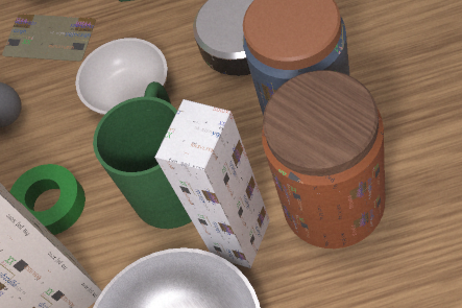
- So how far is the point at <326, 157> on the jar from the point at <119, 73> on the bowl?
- 31 cm
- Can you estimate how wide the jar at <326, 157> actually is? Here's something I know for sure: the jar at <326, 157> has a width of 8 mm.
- It looks closer to 8 cm, so I'd double-check that 8 mm.
